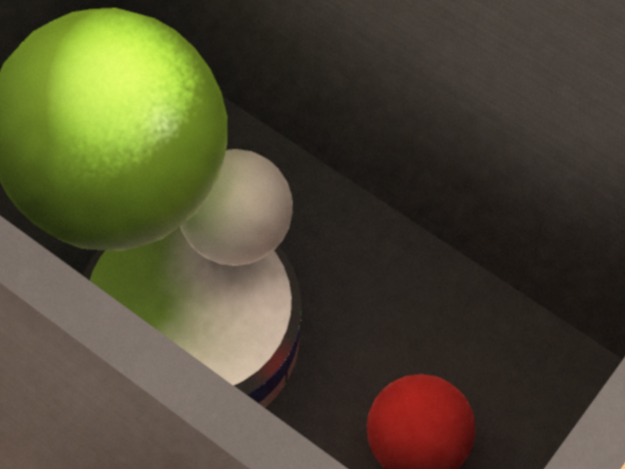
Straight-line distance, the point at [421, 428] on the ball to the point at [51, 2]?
230 mm

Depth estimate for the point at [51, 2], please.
Somewhere near 586 mm.

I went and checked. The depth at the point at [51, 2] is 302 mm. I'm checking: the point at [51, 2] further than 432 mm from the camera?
no

